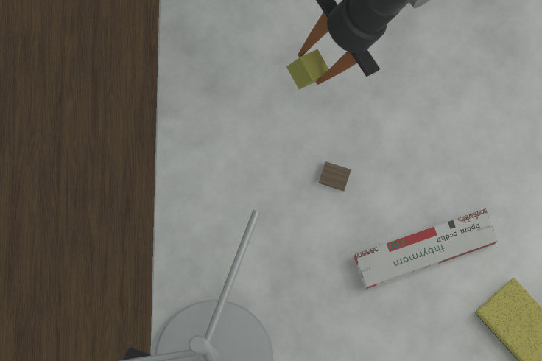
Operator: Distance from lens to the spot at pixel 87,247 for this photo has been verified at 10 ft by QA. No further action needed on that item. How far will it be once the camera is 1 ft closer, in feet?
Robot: That comes to 9 ft.
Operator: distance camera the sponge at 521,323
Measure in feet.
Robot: That's 6.8 ft.
